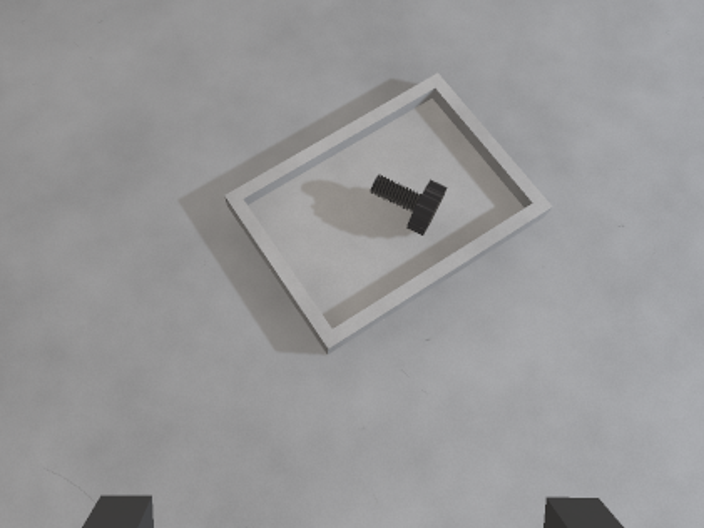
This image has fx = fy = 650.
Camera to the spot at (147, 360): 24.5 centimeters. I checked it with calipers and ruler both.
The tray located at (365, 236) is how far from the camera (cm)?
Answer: 26.7
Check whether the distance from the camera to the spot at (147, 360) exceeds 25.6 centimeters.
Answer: no
